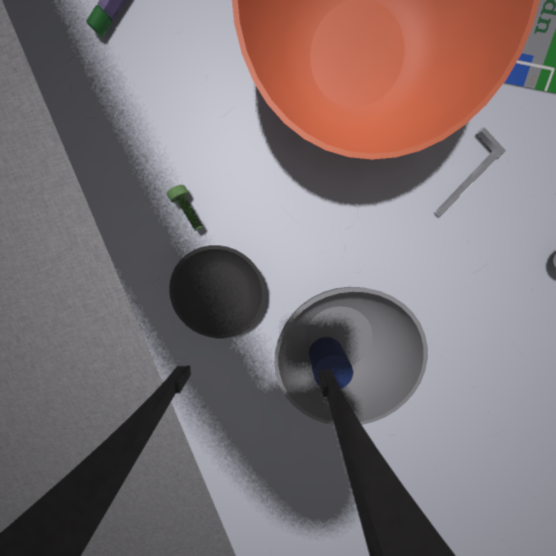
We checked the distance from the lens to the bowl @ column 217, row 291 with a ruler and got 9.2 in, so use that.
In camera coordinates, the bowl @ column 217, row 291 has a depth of 9.2 in.
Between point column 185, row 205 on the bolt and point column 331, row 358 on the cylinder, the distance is 7.2 in.
